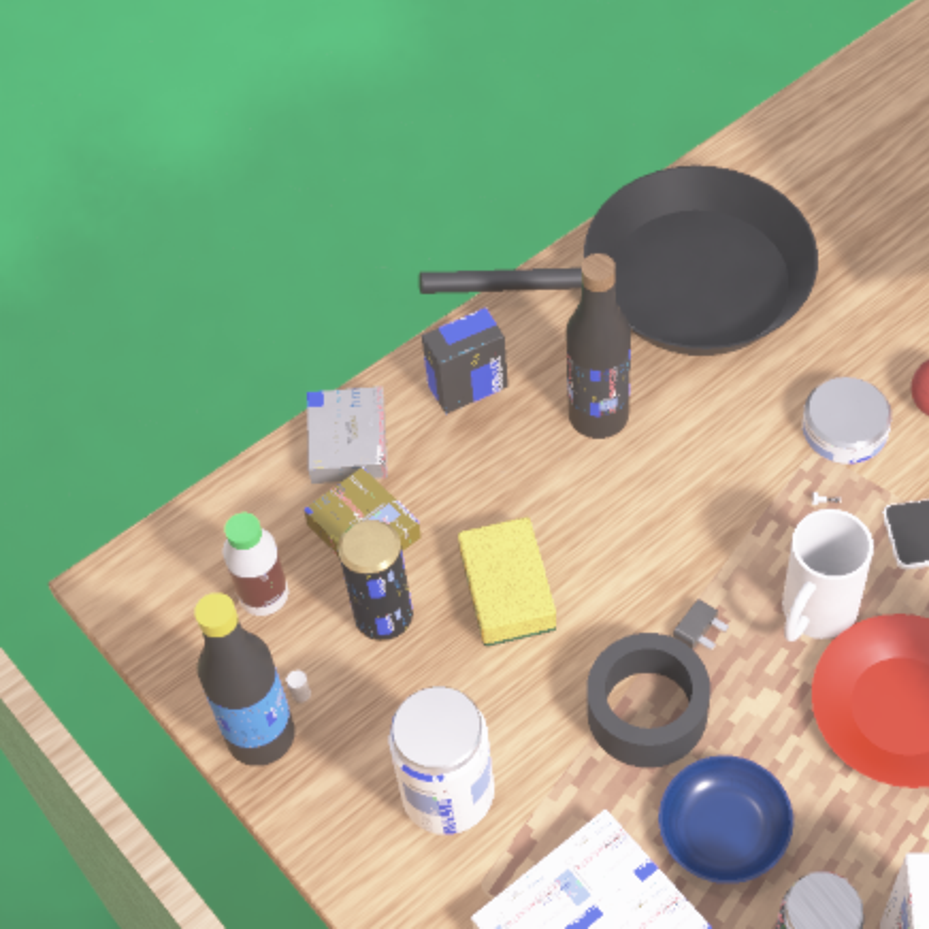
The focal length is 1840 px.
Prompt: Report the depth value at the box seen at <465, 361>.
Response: Around 1.76 metres.

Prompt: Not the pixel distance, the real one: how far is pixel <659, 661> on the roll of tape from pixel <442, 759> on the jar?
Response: Around 0.25 metres.

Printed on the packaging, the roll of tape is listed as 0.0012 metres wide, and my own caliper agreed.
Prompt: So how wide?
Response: Roughly 0.11 metres. The 0.0012 metres figure must have the wrong number or unit.

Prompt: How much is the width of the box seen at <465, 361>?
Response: Around 0.08 metres.

